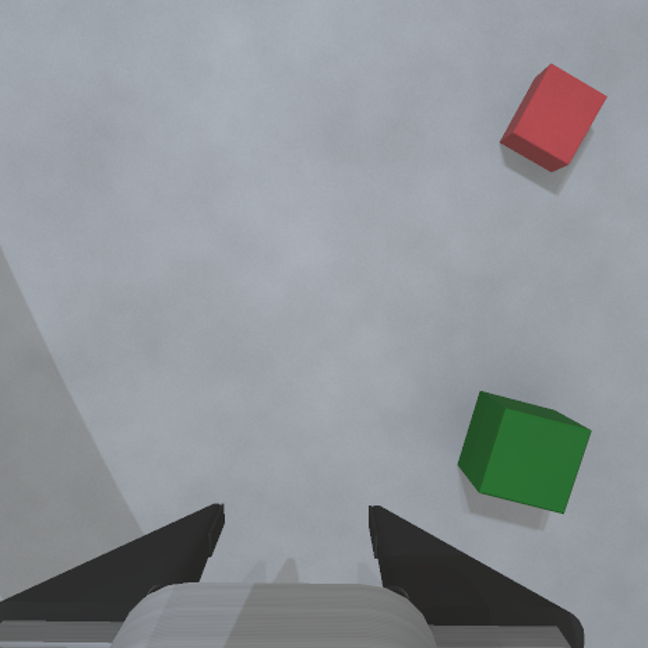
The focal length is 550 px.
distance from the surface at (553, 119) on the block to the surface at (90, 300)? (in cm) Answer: ~19.4 centimeters
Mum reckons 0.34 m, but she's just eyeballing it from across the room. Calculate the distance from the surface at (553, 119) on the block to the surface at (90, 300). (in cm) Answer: ~19.4 centimeters
